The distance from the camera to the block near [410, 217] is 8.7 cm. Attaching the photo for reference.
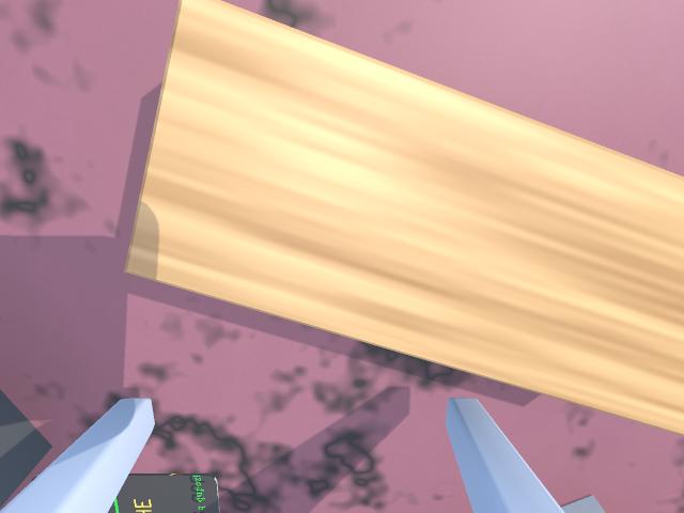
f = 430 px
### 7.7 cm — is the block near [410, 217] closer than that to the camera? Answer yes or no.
No

